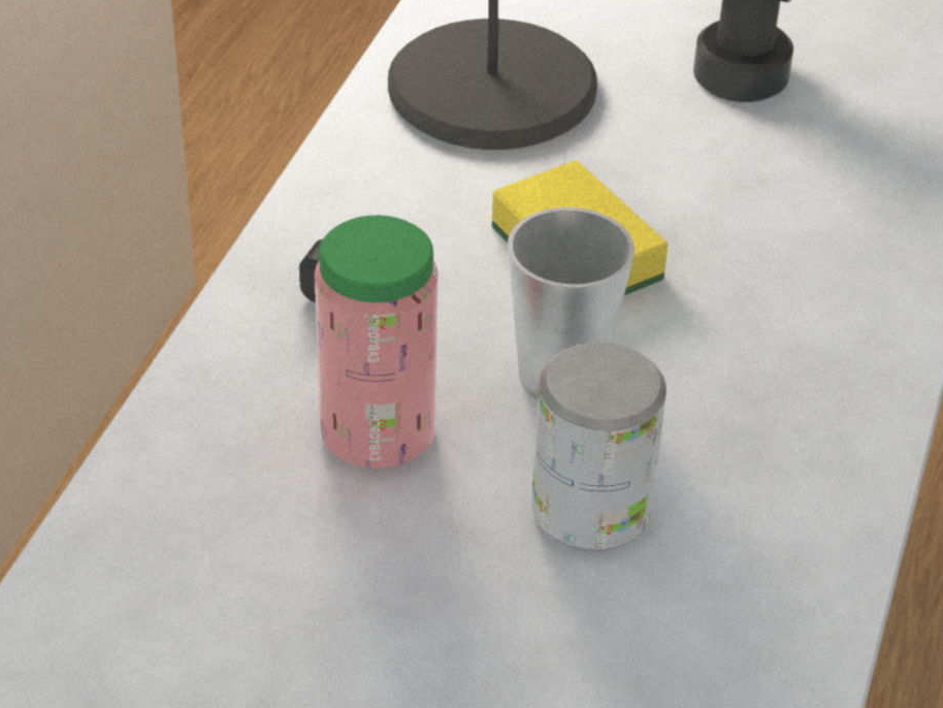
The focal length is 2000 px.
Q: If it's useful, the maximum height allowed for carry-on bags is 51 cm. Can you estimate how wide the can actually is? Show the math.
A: Distance from the camera ≈ 117.1 cm
Edge pixels: (536, 442), (658, 450)
Apparent span = √((658 − 536)² + (450 − 442)²) = 122 px
Actual span = distance from the camera × apparent span ÷ focal length = 117.1 × 122 ÷ 2000 = 7.1 cm
